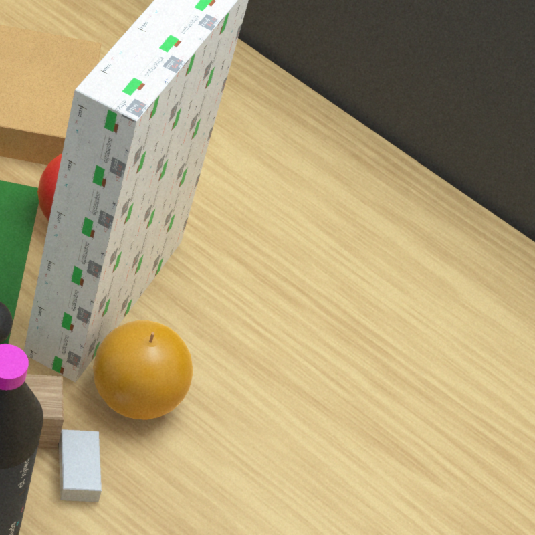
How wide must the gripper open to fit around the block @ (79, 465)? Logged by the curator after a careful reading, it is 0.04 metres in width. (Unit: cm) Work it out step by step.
Real size = 4.0 cm (given)
There's nothing to calculate: the width is 4.0 cm.
